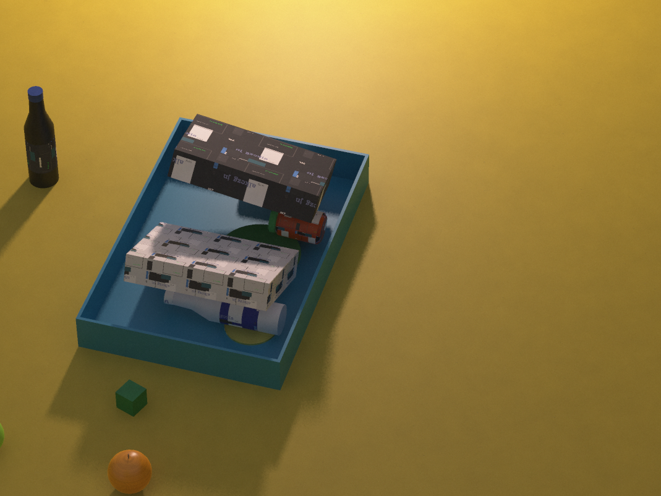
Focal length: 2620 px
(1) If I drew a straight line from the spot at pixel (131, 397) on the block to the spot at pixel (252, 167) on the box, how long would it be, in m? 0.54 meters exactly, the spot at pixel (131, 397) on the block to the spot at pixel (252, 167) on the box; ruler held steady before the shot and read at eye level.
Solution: 0.54
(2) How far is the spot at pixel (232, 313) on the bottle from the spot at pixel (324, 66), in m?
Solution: 0.82
